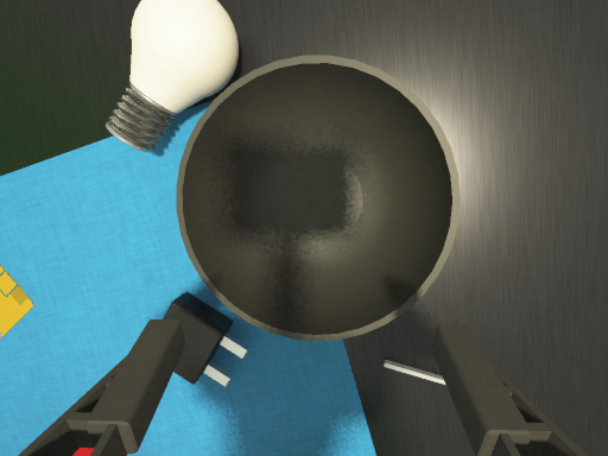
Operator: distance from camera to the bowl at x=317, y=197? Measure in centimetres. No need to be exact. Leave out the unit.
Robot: 19
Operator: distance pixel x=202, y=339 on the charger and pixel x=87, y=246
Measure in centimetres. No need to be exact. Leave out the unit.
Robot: 10
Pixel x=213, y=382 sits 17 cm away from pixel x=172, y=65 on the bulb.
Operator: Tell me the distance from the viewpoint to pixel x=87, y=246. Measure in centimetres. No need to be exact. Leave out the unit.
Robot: 20
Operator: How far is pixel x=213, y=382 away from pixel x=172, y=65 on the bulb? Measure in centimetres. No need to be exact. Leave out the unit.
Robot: 17
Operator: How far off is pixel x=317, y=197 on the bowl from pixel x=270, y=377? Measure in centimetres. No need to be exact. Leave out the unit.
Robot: 11
